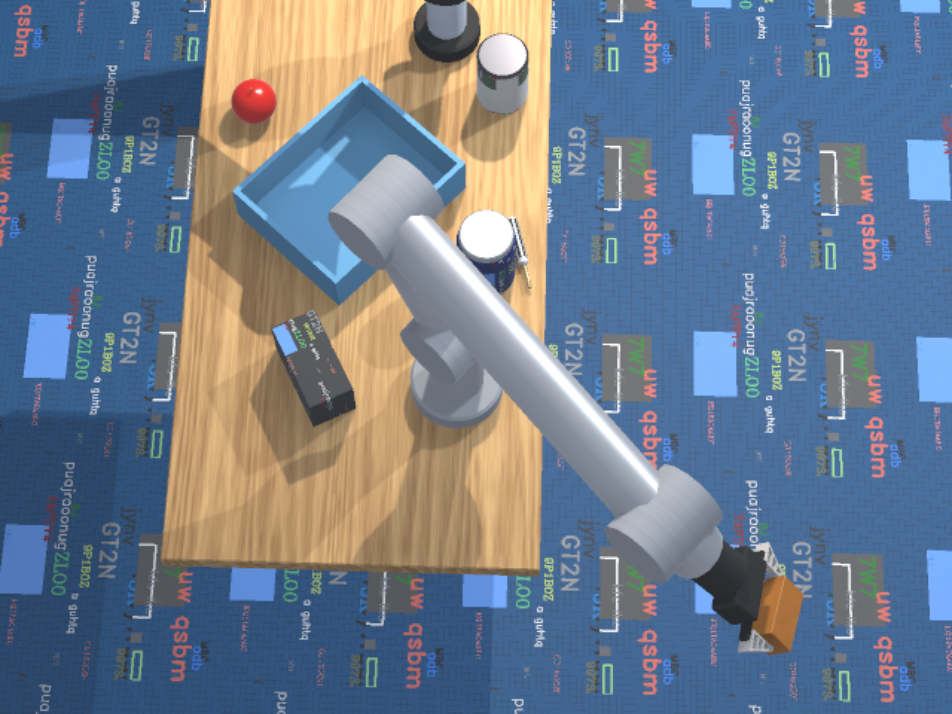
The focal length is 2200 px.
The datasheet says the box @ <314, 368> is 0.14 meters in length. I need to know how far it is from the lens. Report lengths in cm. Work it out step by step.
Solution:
True size = 14.0 cm (from the question)
Endpoints: (291, 320), (336, 415)
Apparent size = sqrt((336 - 291)^2 + (415 - 320)^2) = 105 px
Depth = focal length * true size / apparent size = 2200 * 14.0 / 105 = 293.3 cm
